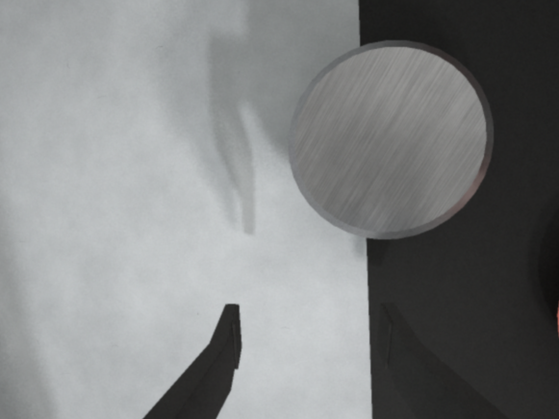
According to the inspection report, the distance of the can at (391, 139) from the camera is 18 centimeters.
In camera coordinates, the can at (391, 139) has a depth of 18 centimeters.
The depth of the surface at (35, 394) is 32 centimeters.
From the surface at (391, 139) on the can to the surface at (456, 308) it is 13 centimeters.
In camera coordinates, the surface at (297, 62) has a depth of 23 centimeters.
